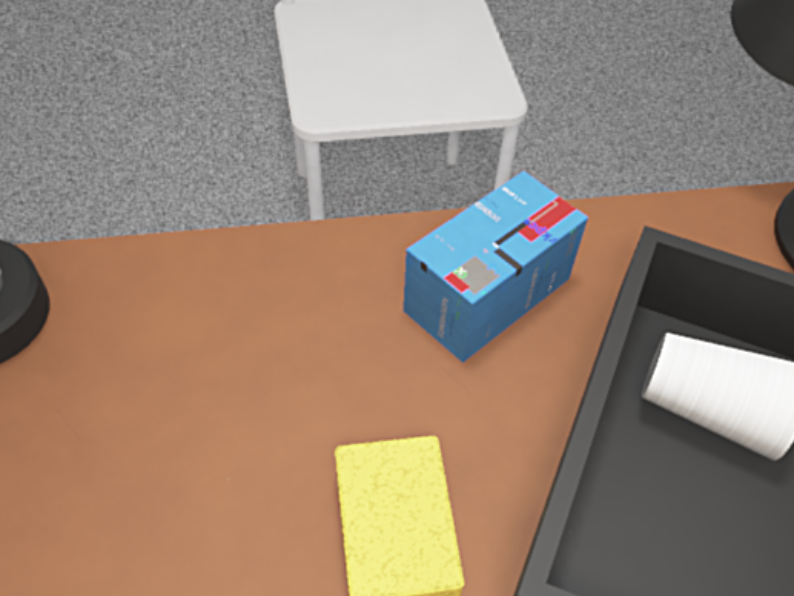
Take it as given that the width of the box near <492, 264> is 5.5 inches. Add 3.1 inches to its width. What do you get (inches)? 8.6 inches
